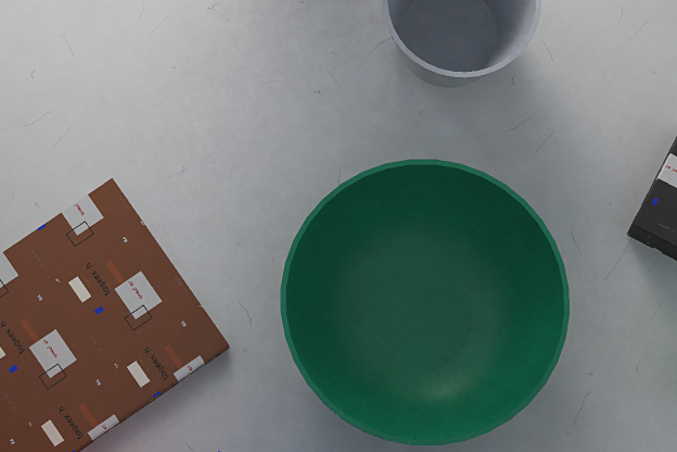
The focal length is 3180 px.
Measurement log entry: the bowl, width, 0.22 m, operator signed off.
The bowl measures 0.22 m across.
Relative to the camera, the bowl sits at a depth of 2.52 m.
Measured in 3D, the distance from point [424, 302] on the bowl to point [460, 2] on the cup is 0.25 m.
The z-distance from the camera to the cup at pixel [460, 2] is 2.57 m.
